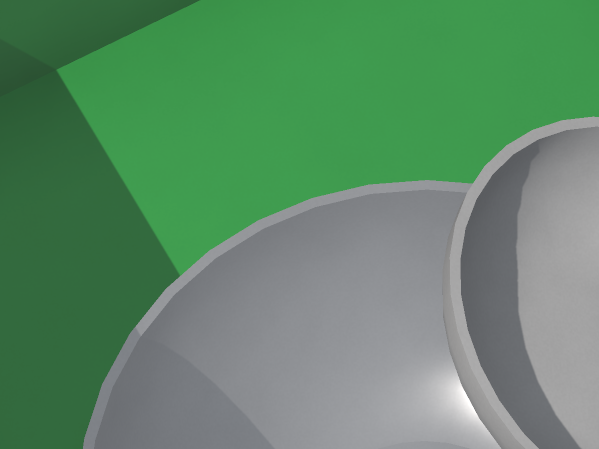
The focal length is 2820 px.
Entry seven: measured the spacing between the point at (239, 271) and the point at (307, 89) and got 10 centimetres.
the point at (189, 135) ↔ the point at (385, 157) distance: 6 centimetres
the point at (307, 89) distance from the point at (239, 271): 10 centimetres
